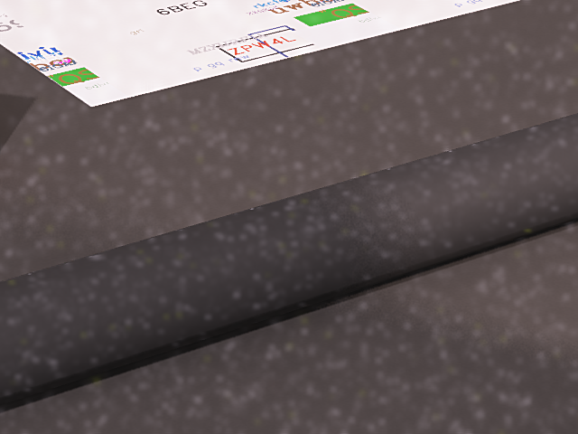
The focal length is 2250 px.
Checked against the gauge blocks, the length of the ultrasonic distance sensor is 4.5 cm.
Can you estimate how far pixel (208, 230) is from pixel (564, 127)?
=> Straight line: 10.1 cm.
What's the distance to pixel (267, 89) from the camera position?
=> Pixel (267, 89) sits about 62.7 cm away.
